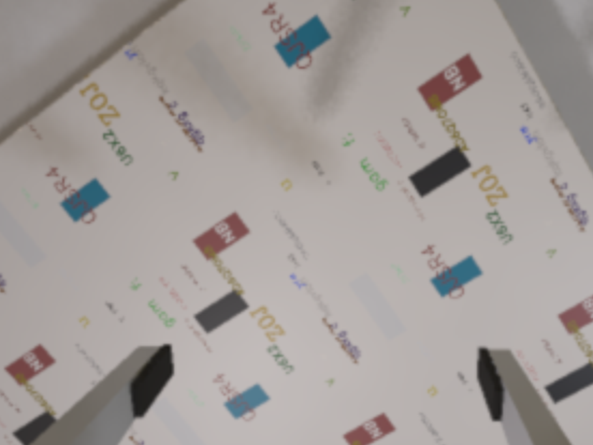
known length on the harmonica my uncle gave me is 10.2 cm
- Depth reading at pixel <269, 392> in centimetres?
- Measured from the camera, pixel <269, 392> is 20.4 cm away.
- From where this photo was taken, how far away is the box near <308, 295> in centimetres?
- Measured from the camera, the box near <308, 295> is 19.2 cm away.
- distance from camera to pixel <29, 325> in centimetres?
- Pixel <29, 325> is at a depth of 21.4 cm.
